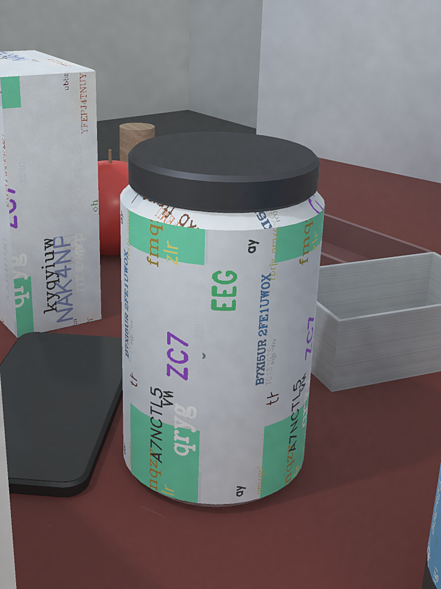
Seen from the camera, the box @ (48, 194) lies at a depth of 0.514 metres.
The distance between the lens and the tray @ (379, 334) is 0.486 metres.
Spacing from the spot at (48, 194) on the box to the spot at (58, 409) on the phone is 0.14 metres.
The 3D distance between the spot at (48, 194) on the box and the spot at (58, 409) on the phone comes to 0.14 metres.
